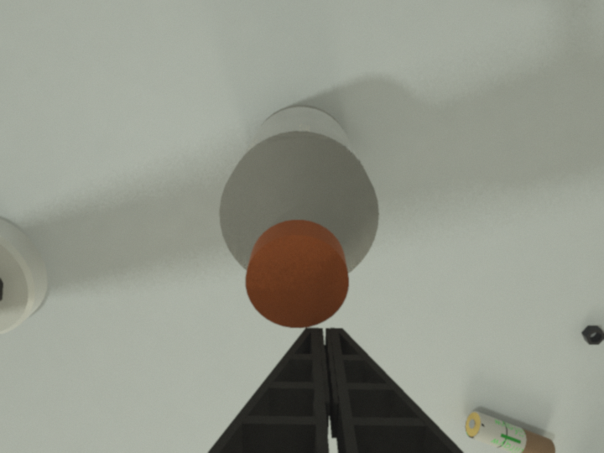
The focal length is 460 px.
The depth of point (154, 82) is 29.3 cm.
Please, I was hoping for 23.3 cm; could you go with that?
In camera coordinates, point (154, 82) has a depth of 29.3 cm.
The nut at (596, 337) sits 35.4 cm from the camera.
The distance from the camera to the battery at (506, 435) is 36.7 cm.
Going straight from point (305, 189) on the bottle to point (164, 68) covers 18.2 cm.
